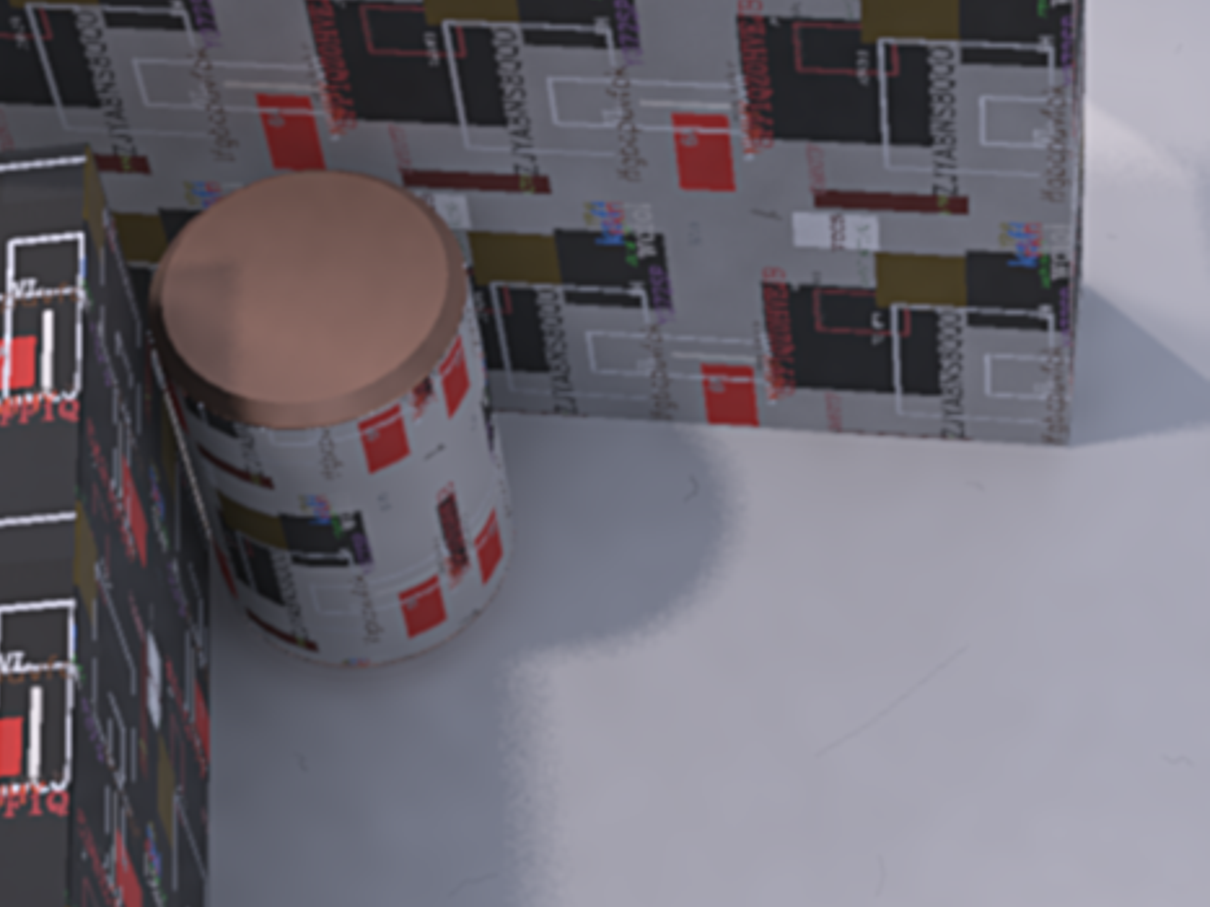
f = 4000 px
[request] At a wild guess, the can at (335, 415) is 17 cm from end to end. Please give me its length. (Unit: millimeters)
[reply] approx. 126 mm
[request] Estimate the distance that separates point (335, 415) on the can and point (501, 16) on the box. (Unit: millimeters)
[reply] approx. 96 mm
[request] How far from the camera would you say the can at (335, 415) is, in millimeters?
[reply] approx. 895 mm
